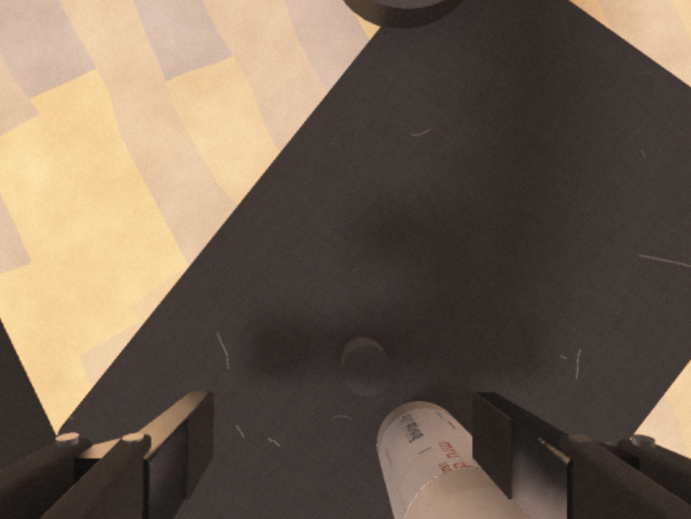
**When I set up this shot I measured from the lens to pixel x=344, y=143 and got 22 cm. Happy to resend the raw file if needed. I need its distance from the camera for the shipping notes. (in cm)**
22

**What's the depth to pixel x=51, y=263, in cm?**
21.1

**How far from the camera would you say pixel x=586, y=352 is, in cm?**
21.3

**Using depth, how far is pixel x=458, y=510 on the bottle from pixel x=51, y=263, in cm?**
22.7

